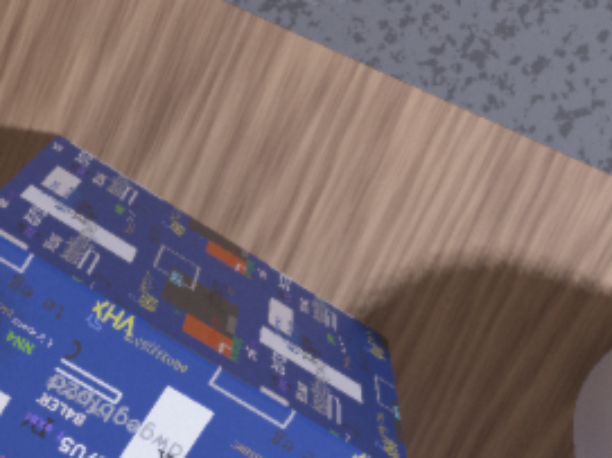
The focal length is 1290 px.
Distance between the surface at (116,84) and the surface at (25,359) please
91 mm

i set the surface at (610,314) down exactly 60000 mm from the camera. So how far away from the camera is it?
60000 mm can't be right. It looks like about 318 mm.

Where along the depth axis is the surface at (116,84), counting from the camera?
305 mm

